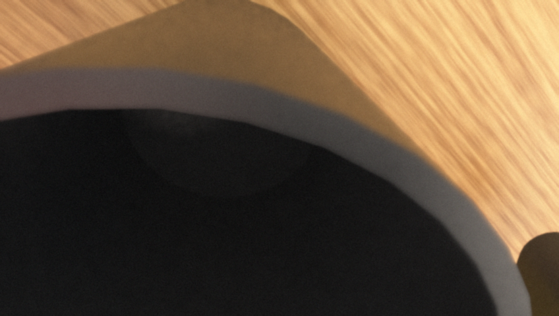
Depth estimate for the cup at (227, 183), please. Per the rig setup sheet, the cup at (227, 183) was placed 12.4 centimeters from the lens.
12.4 centimeters
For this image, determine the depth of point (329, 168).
approx. 10.8 centimeters
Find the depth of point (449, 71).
approx. 11.4 centimeters
